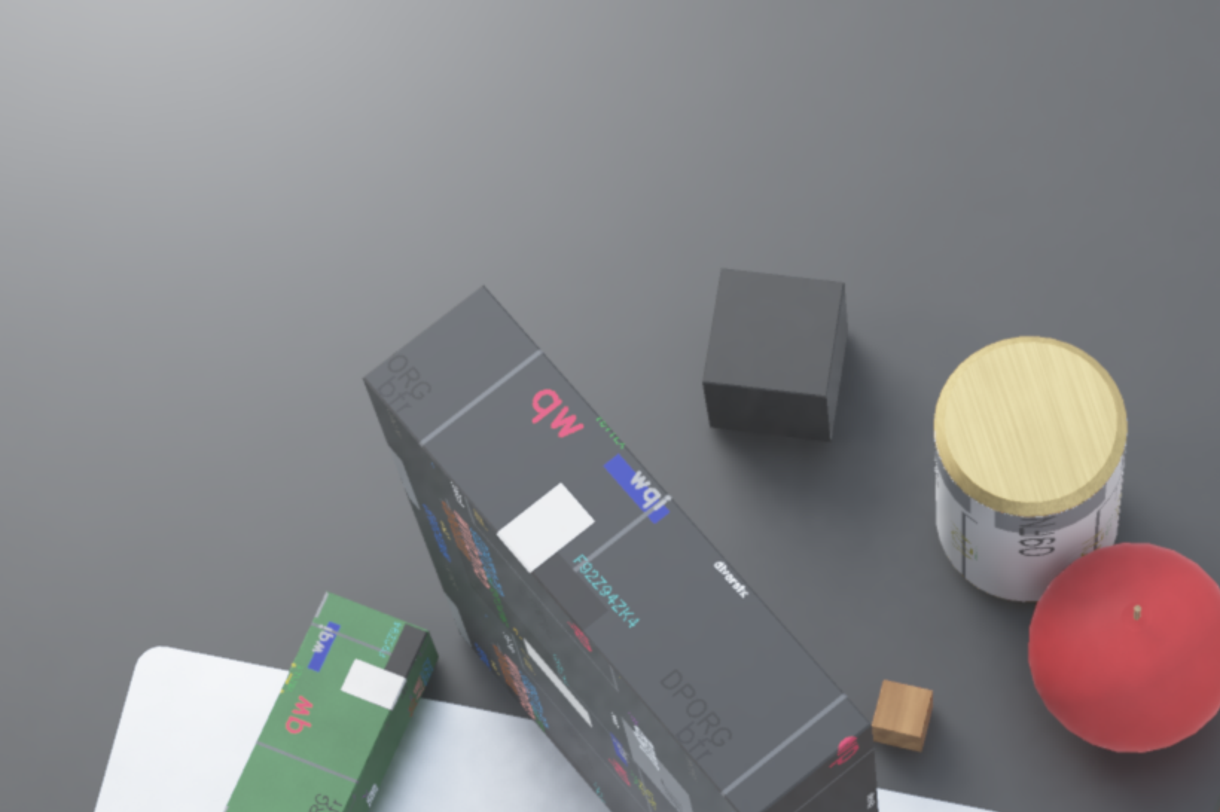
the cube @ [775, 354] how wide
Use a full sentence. The cube @ [775, 354] has a width of 0.05 metres.
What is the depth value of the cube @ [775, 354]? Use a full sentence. The camera is separated from the cube @ [775, 354] by 1.63 metres.
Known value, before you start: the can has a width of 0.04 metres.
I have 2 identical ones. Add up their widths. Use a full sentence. That would be 0.08 metres.
